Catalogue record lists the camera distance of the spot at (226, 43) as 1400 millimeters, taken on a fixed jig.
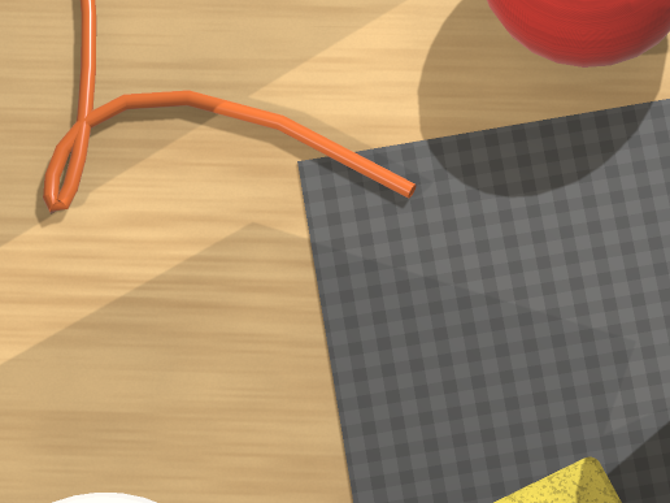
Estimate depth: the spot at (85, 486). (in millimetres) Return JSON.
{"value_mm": 1331}
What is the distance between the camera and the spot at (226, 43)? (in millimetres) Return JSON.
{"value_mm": 1400}
